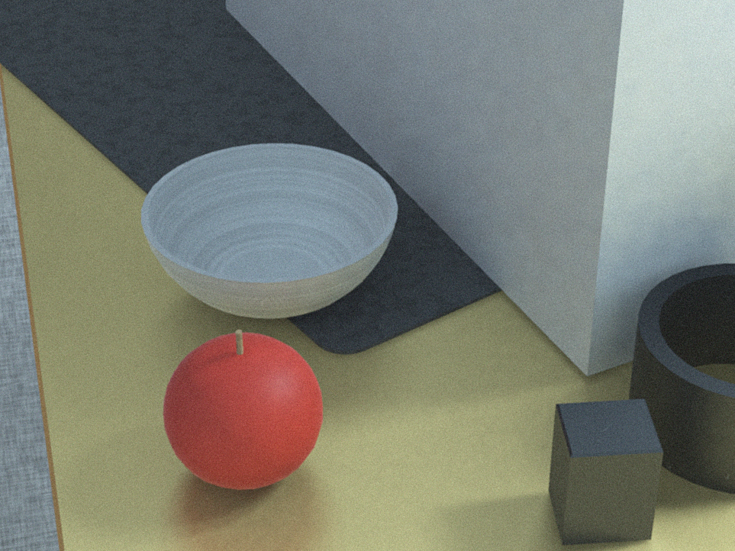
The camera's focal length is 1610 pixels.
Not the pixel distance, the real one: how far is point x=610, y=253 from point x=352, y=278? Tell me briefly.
As the crow flies, point x=610, y=253 to point x=352, y=278 is 11.4 centimetres.
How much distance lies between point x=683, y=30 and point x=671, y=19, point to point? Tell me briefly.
Between point x=683, y=30 and point x=671, y=19, the distance is 0.9 centimetres.
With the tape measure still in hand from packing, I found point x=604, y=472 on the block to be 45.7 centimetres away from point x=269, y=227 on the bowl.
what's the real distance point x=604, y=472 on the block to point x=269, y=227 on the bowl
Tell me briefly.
Going straight from point x=604, y=472 on the block to point x=269, y=227 on the bowl covers 45.7 centimetres.
